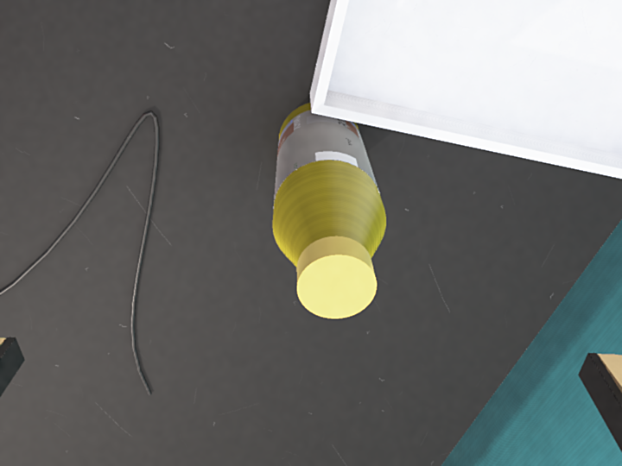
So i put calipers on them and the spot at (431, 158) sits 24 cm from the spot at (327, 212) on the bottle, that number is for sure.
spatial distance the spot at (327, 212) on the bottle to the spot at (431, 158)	24 cm.
